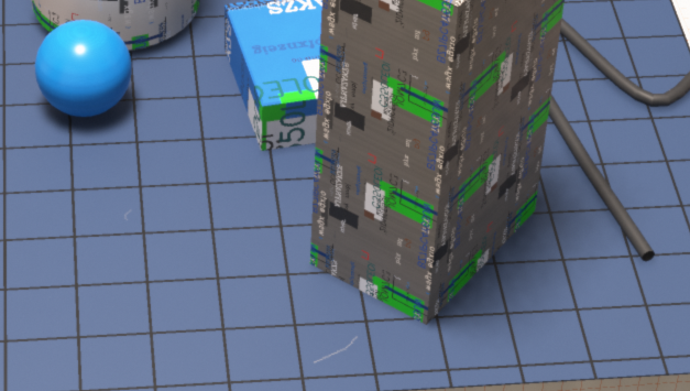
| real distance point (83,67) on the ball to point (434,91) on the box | 20.1cm |
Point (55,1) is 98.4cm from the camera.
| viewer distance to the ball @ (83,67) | 93.7cm |
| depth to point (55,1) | 98.4cm |
